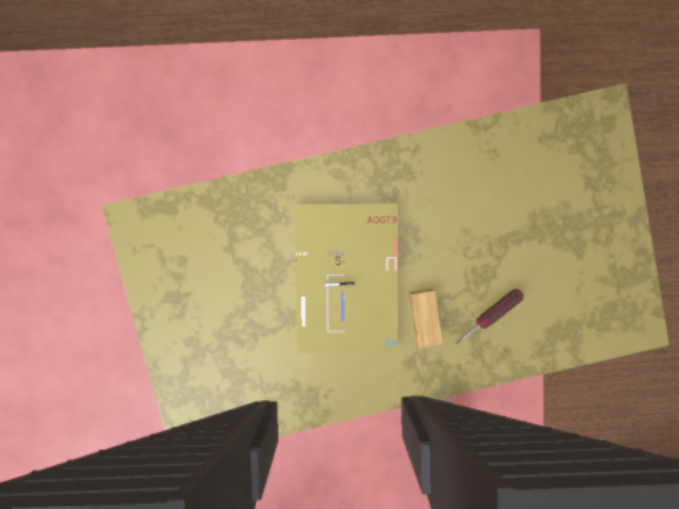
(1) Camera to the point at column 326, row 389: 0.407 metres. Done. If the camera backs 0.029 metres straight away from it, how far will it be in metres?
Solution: 0.436 metres
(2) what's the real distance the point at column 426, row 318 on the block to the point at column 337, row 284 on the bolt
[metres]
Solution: Approximately 0.117 metres
